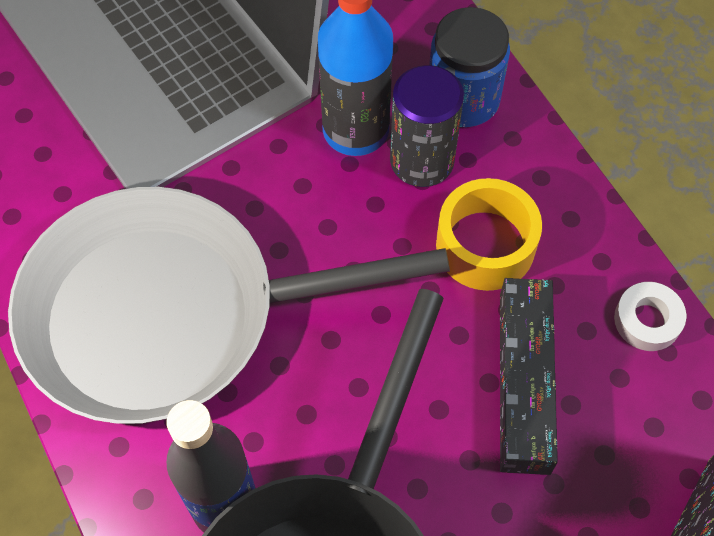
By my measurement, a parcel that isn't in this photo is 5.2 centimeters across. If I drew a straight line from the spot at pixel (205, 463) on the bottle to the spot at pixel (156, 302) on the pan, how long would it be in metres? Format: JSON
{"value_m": 0.285}
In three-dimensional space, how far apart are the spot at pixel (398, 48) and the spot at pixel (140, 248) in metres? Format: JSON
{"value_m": 0.358}
